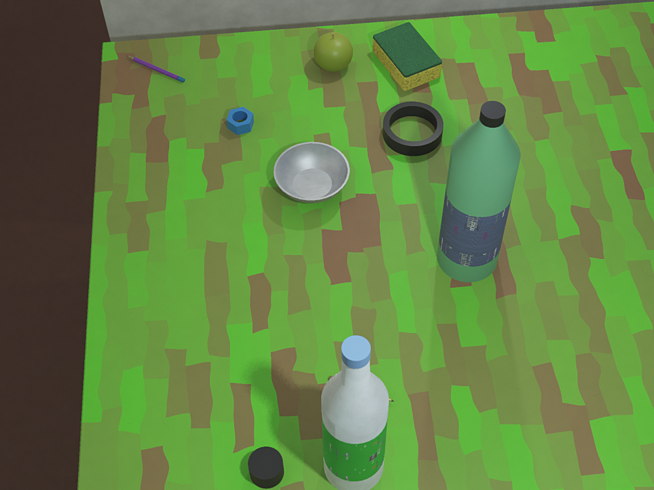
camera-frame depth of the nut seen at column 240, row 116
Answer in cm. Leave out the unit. 160
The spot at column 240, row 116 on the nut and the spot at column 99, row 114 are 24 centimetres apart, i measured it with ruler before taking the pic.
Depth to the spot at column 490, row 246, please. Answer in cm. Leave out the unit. 139
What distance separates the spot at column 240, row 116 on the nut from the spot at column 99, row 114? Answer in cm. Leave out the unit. 24
